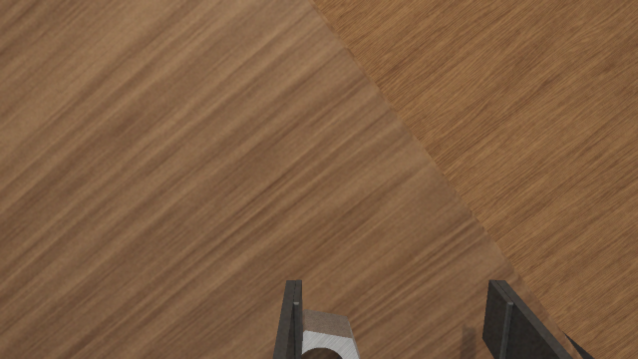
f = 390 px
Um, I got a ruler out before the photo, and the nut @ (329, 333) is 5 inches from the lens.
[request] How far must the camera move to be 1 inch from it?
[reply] 4 inches.
